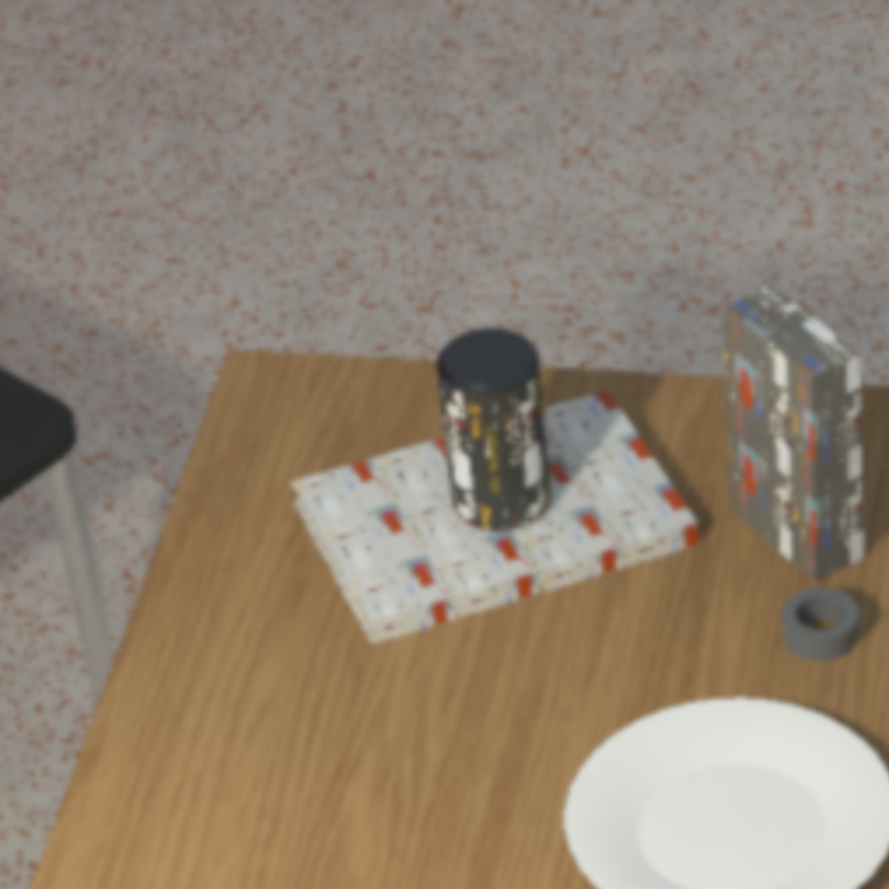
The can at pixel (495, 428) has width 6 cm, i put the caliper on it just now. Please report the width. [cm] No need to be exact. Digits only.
6
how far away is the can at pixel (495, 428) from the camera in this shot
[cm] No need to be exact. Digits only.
231
